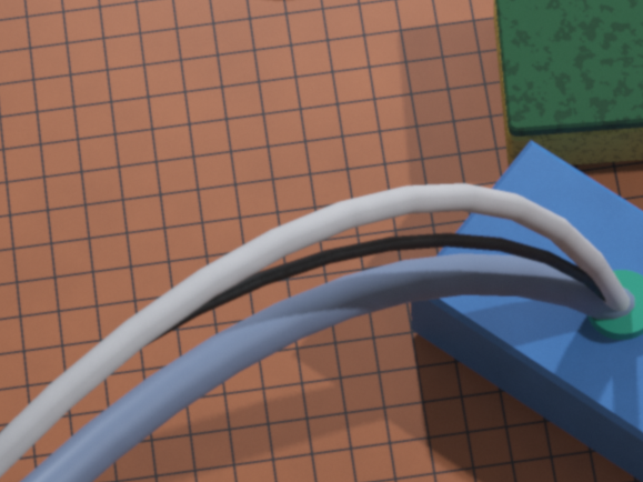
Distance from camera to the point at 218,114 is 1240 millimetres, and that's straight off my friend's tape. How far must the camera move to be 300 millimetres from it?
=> That would be 940 millimetres.
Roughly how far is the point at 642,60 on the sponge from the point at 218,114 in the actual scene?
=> 155 millimetres
